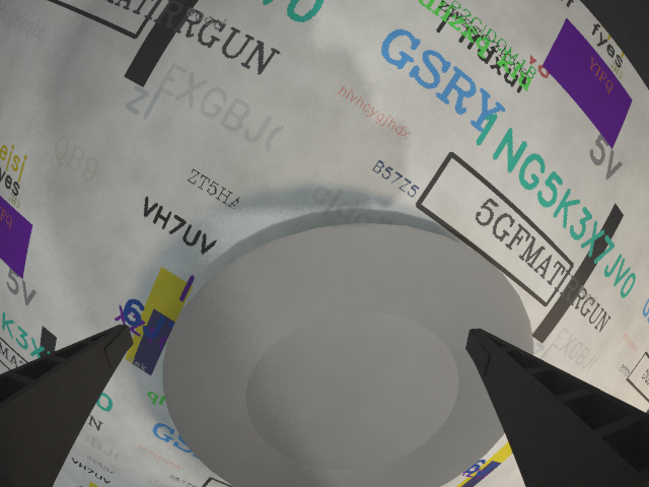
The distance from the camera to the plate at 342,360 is 19.2 cm.
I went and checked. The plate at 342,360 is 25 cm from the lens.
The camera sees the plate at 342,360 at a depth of 25 cm.
